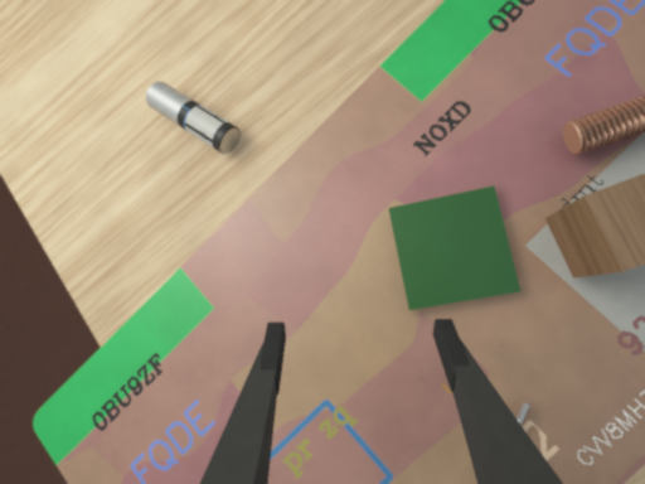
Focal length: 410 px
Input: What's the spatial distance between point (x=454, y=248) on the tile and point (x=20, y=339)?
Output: 1589 mm
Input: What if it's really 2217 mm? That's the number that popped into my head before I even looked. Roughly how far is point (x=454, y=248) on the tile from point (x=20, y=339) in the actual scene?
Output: 1589 mm
